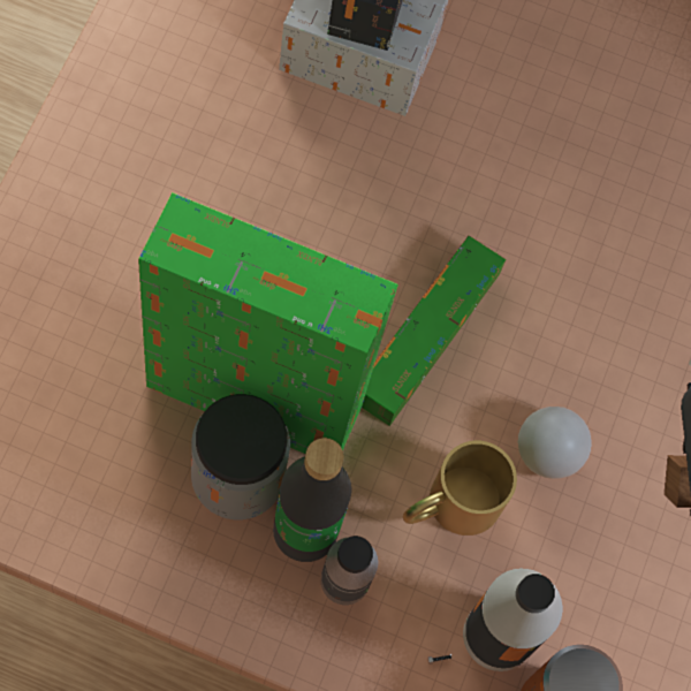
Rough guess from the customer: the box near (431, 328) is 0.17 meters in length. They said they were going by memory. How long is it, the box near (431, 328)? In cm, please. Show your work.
Distance from the camera ≈ 161.4 cm
Opposite edges: (369, 411), (487, 248)
Size in the image = √((487 - 369)² + (411 - 248)²) = 201 px
Focal length ≈ 1700 px
True size = distance from the camera · size in the image / focal length = 161.4 · 201 / 1700 = 19.1 cm
